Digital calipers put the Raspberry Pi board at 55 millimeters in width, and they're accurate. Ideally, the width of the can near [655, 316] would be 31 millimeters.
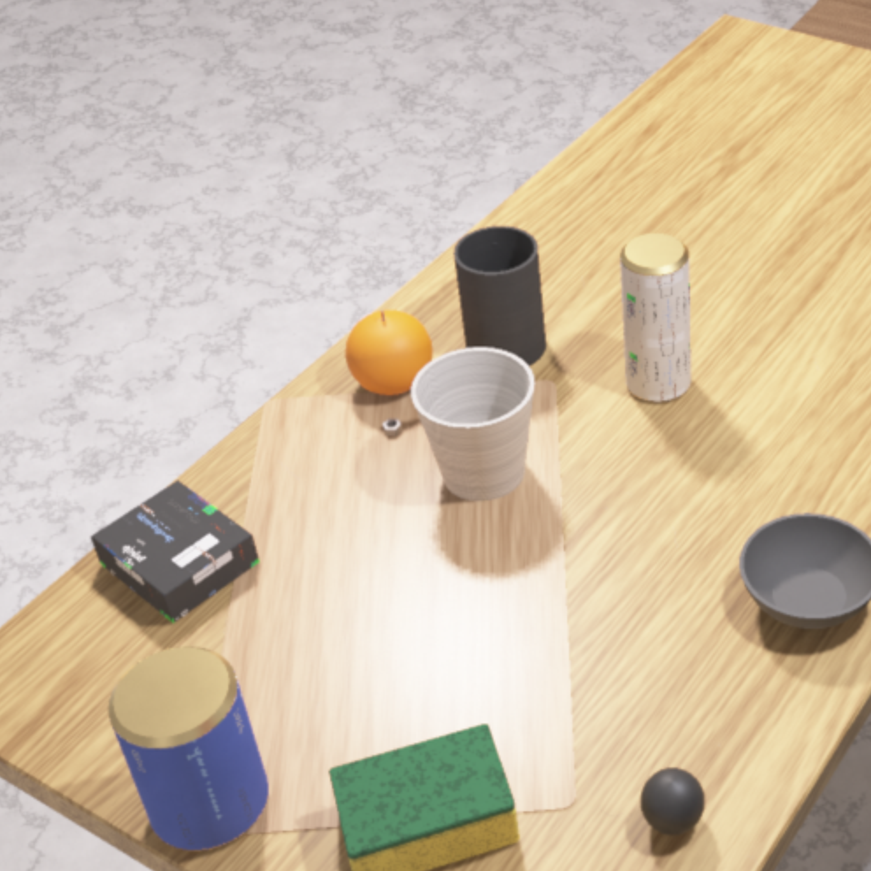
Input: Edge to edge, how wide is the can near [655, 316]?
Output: For the can near [655, 316], the width is 50 millimeters.
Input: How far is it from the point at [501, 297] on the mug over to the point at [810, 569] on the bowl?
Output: A straight line from the point at [501, 297] on the mug to the point at [810, 569] on the bowl would be 335 millimeters long.
